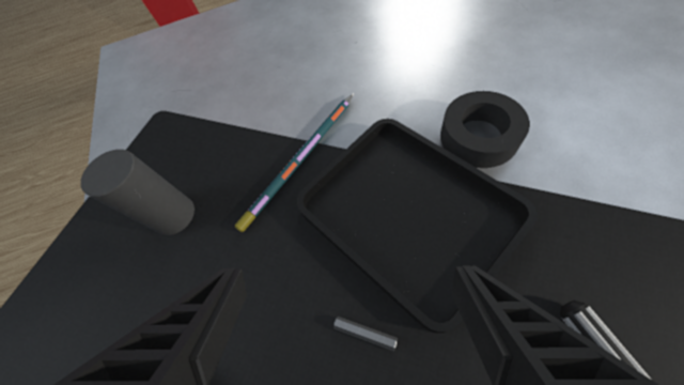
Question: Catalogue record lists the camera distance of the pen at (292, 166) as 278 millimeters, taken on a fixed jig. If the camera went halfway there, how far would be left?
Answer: That would be 139 millimeters.

